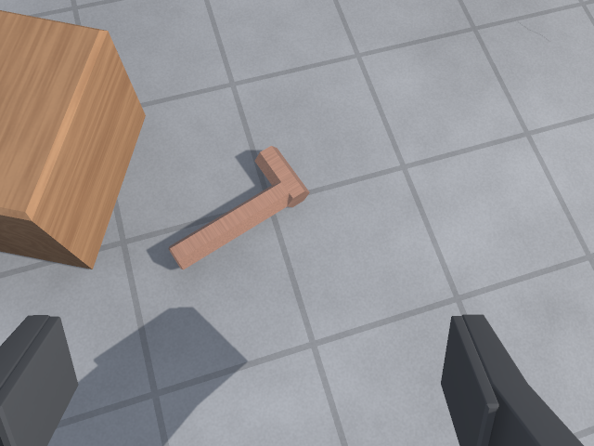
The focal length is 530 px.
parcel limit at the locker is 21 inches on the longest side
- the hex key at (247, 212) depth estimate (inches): 6
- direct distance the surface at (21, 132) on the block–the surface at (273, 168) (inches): 3
